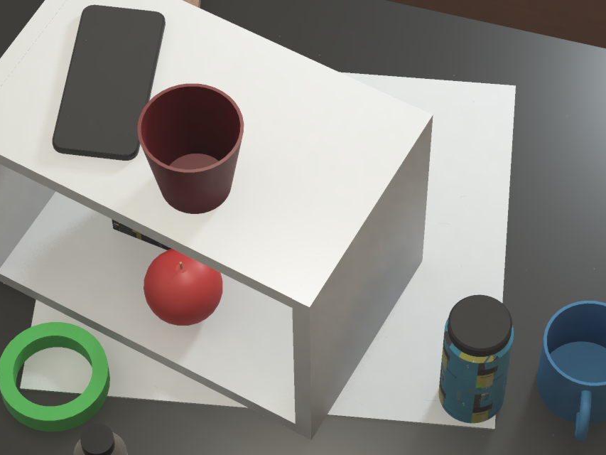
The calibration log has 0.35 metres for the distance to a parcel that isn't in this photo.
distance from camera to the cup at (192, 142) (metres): 1.99
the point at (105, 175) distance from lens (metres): 1.99
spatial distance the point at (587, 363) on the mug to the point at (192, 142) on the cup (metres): 0.47
